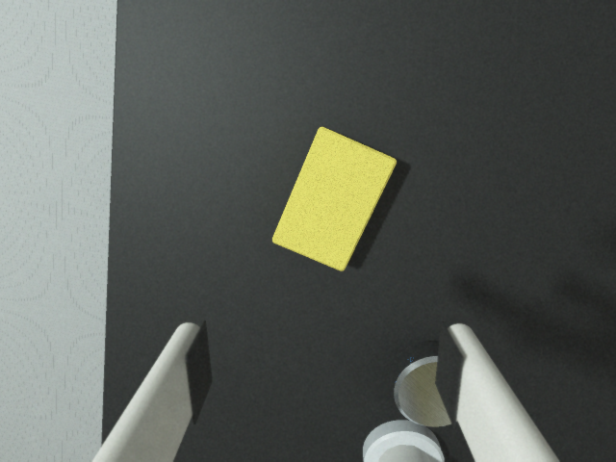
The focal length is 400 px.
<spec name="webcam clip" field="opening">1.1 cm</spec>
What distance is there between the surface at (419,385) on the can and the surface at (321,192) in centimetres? 22
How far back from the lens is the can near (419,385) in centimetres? 40
